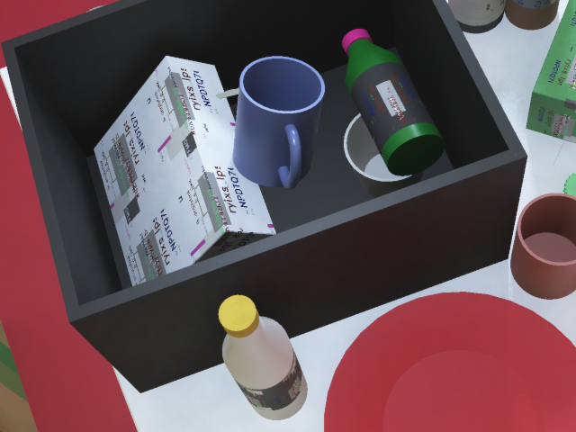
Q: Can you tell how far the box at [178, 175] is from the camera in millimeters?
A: About 942 millimeters.
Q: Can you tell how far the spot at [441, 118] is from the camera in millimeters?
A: About 1020 millimeters.
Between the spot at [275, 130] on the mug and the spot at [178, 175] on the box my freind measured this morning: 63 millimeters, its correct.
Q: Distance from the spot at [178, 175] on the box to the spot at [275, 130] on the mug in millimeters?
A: 63 millimeters.
